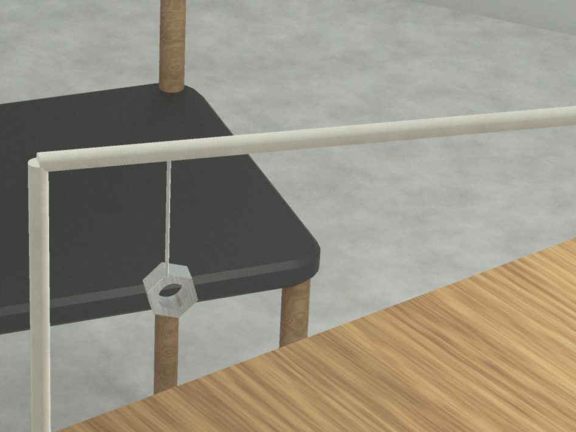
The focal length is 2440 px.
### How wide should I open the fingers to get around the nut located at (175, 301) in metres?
0.03 m

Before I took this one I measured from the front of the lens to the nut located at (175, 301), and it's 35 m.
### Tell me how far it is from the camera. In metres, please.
I think there's been a mix-up: it looks like 1.35 m, not 35 m.

